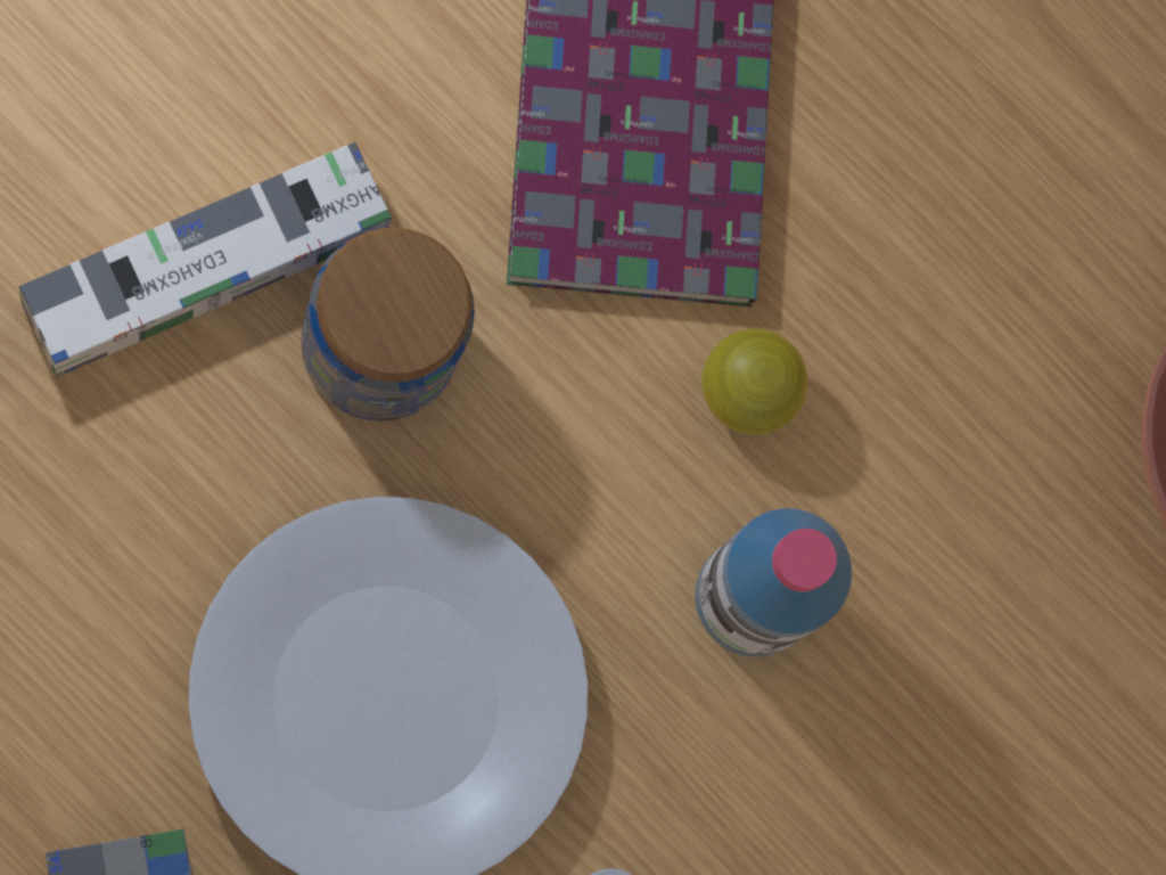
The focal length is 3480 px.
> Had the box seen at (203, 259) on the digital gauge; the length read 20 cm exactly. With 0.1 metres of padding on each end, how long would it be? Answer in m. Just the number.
0.4
